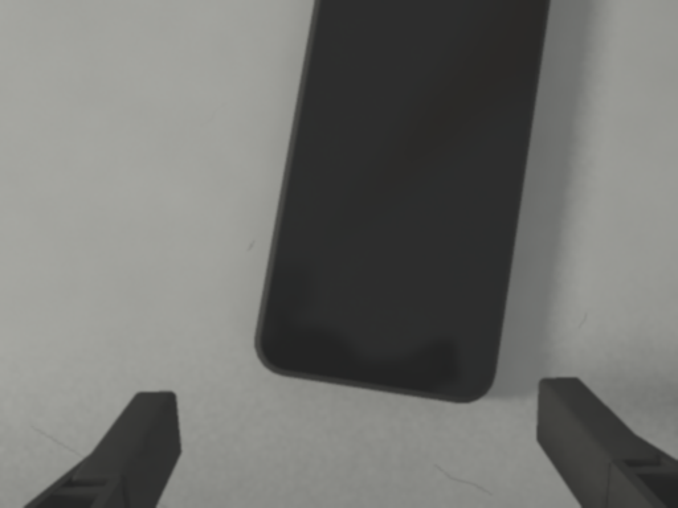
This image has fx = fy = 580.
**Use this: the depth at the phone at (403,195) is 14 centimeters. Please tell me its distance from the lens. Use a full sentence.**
Measured from the camera, the phone at (403,195) is 14 centimeters away.

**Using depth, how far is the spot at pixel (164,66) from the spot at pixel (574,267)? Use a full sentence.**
Measured point to point, the spot at pixel (164,66) and the spot at pixel (574,267) are 11.6 centimeters apart.

